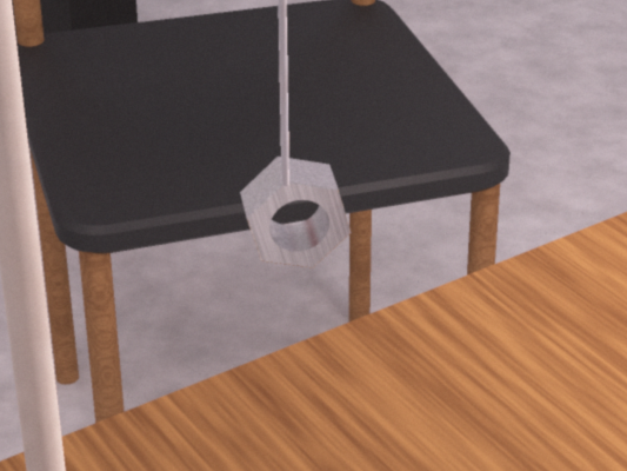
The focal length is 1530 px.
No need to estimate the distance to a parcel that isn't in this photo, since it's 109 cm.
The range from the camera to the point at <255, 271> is 212.1 cm.
